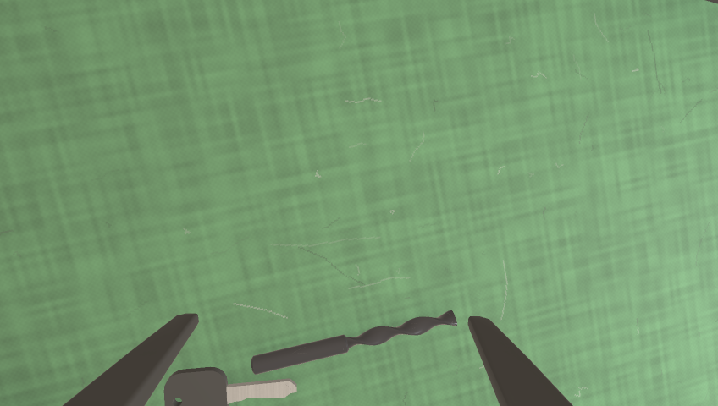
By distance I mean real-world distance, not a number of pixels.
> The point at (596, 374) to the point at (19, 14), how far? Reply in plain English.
Estimated: 0.314 m.
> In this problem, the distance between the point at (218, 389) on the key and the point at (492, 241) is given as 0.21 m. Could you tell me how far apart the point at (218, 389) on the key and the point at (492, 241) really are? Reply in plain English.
Straight line: 0.21 m.
